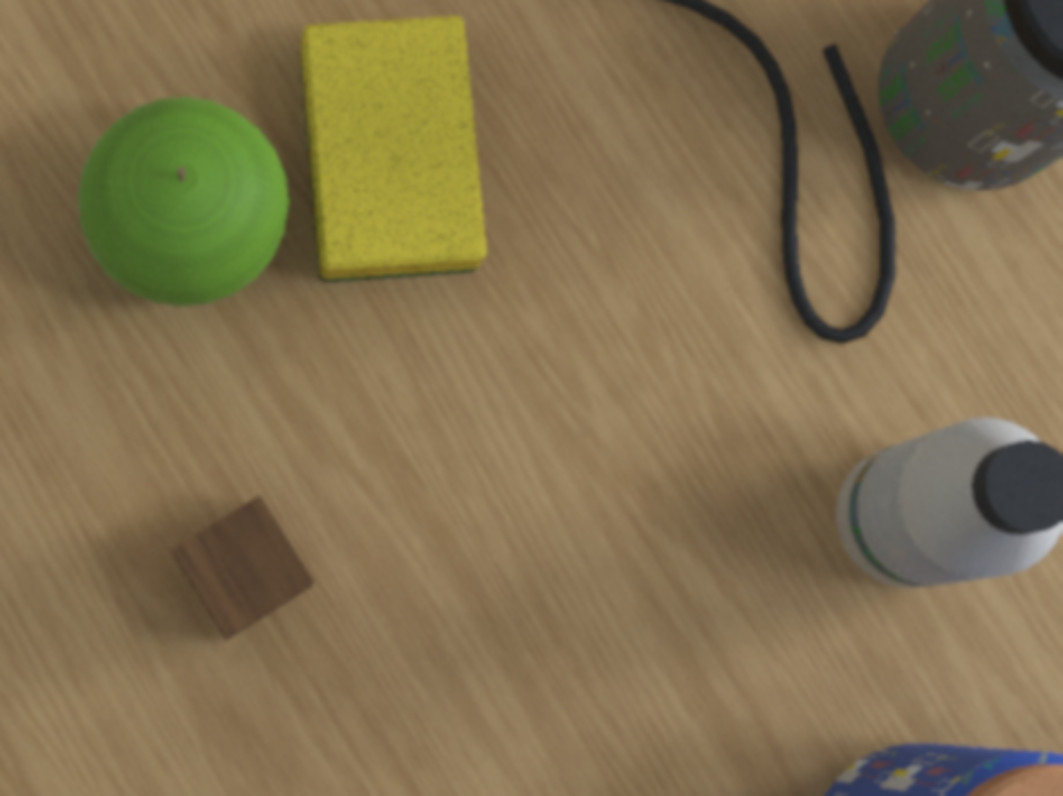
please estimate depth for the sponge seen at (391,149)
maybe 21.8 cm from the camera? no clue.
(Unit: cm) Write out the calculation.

Physical span ≈ 6.1 cm
Endpoints: (310, 155), (473, 141)
Apparent span = √((473 − 310)² + (155 − 141)²) = 164 px
Focal length ≈ 2010 px
Depth = focal length × physical span / apparent span = 2010 × 6.1 / 164 = 74.8 cm
